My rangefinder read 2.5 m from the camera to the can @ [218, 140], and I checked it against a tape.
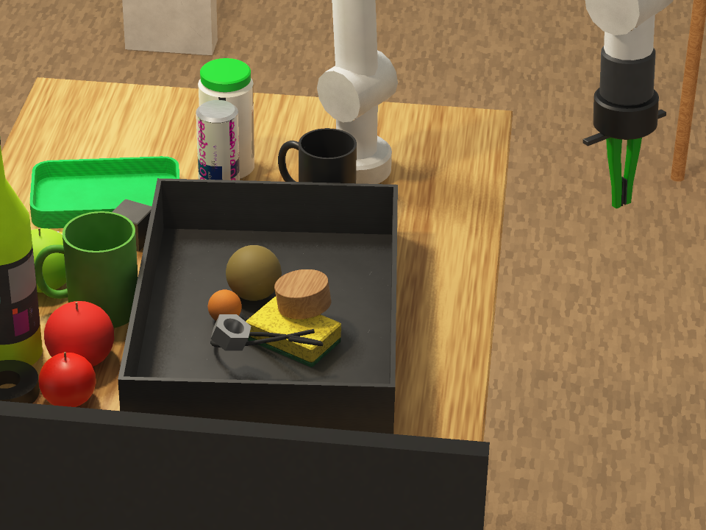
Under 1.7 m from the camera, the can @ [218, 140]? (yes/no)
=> No.
